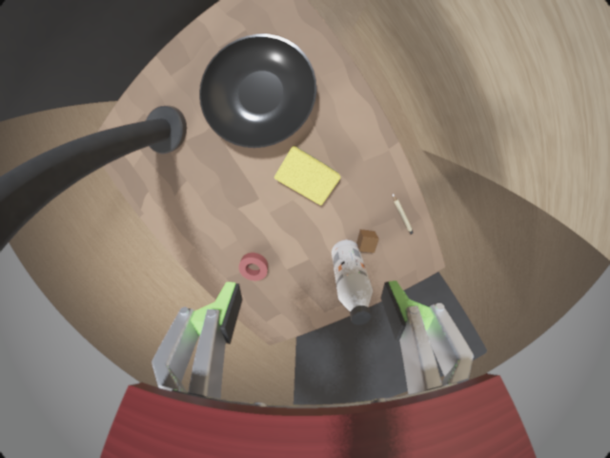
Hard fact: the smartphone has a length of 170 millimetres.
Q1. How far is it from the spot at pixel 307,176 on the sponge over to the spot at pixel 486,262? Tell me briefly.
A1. Roughly 1886 millimetres.

